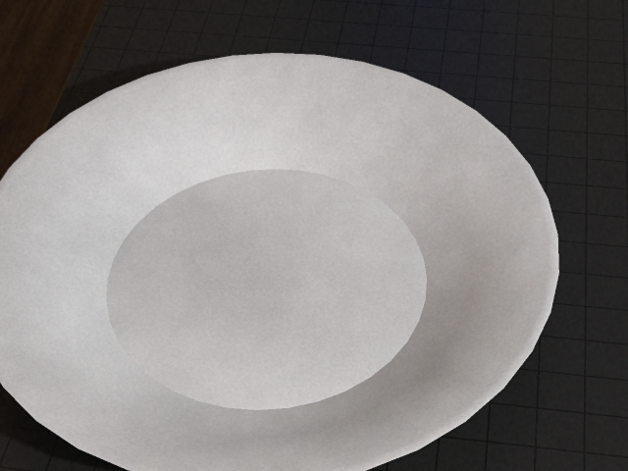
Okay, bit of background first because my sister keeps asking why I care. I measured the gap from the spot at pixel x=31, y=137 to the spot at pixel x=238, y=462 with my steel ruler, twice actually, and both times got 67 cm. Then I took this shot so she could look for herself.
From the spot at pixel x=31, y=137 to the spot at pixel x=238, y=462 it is 67 cm.
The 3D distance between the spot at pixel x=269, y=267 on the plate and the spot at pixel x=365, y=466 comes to 11.8 cm.
